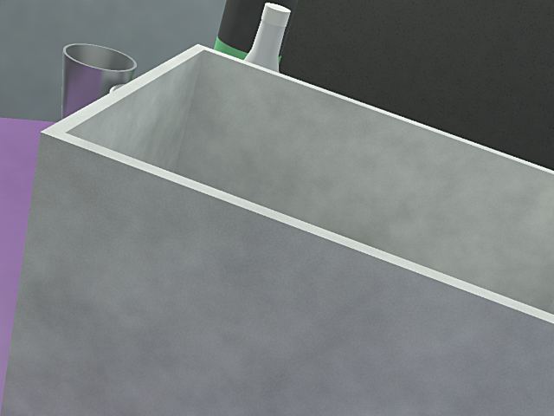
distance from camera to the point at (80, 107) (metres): 0.807
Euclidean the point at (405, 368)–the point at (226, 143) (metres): 0.307
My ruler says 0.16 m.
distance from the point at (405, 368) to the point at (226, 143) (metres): 0.16
